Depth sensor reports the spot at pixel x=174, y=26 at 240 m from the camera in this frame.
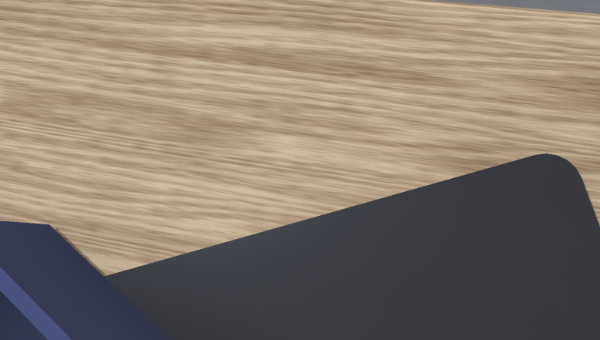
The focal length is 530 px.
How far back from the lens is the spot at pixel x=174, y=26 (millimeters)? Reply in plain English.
240 m can't be right. It looks like about 241 mm.
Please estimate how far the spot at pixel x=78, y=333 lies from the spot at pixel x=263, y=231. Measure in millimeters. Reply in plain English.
Looks like 76 mm.
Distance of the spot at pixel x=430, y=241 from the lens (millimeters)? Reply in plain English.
Its depth is about 203 mm.
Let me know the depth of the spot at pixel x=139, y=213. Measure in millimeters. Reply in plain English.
Approximately 230 mm.
